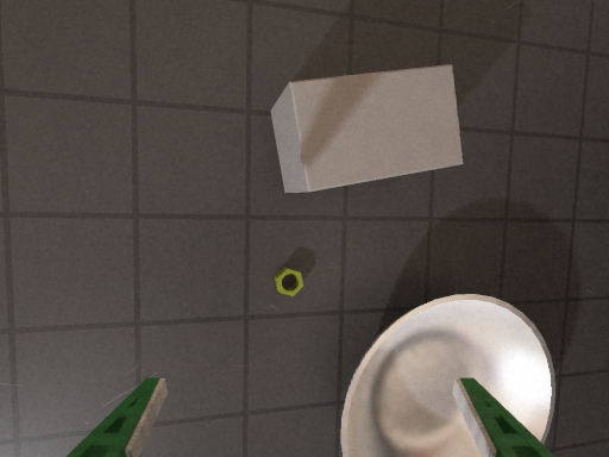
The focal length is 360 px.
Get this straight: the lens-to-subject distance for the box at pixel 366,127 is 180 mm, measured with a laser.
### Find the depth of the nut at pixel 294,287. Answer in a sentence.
The depth of the nut at pixel 294,287 is 239 mm.

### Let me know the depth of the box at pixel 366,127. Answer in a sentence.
In camera coordinates, the box at pixel 366,127 has a depth of 180 mm.

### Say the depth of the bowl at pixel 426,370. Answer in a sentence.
The distance from the camera to the bowl at pixel 426,370 is 268 mm.

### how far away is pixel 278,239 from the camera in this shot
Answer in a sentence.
The depth of pixel 278,239 is 238 mm.

